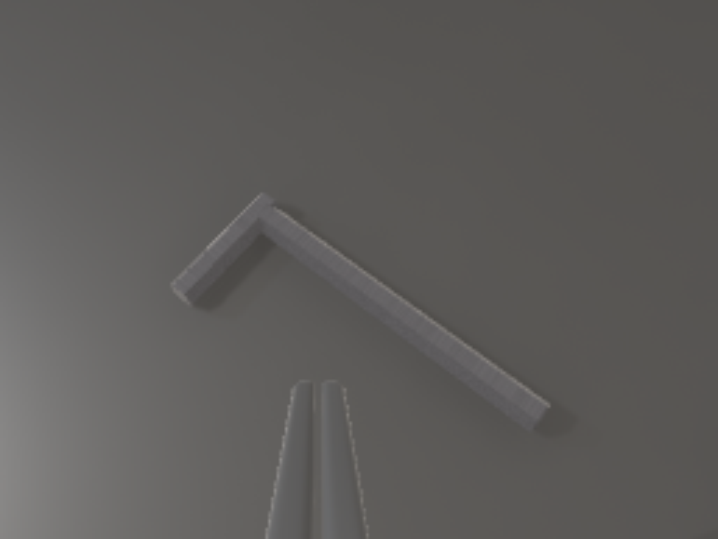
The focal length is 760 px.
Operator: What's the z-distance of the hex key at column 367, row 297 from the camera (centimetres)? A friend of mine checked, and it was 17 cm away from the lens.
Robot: 17 centimeters
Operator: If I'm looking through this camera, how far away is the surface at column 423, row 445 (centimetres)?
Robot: 16.3 centimeters
